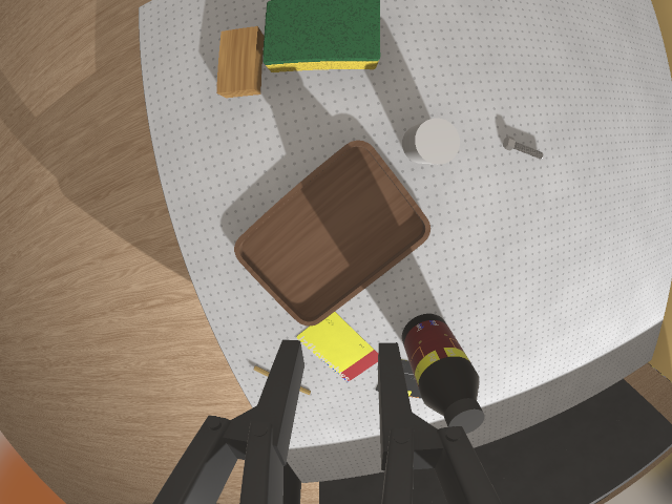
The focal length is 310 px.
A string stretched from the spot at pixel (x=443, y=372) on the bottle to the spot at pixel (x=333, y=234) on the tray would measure 15.9 cm.
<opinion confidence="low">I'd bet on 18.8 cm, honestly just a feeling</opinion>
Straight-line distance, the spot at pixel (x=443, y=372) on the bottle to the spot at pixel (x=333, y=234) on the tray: 15.9 cm.
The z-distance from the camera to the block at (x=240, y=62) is 22.8 cm.
